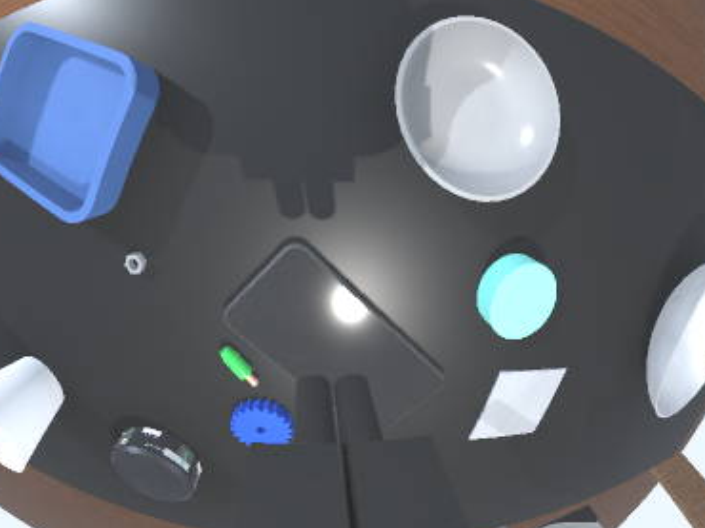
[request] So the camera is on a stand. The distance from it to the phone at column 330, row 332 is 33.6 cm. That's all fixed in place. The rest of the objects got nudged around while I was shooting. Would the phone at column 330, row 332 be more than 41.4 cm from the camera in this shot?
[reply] no
